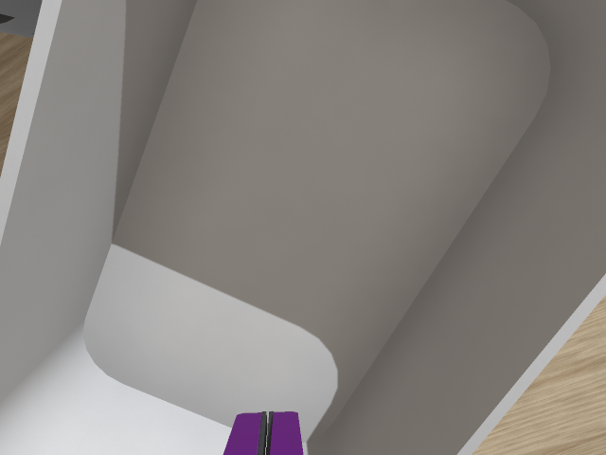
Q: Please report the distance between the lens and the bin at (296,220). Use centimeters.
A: 17.8 centimeters
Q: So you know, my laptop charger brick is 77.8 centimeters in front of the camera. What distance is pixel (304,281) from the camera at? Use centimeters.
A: 18.7 centimeters
